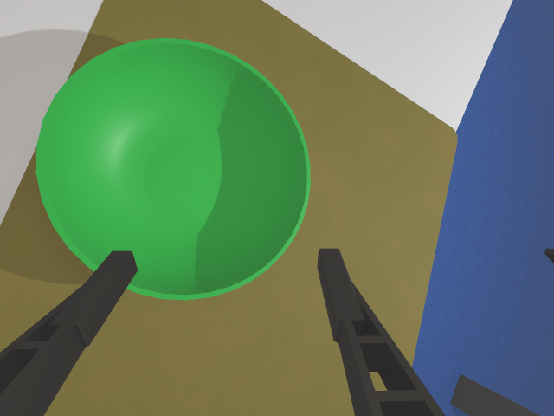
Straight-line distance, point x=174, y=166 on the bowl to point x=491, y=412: 180.3 centimeters.
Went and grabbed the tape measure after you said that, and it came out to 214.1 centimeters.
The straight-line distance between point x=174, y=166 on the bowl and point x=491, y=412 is 214.1 centimeters.
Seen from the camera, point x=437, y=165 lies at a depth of 37.6 centimeters.
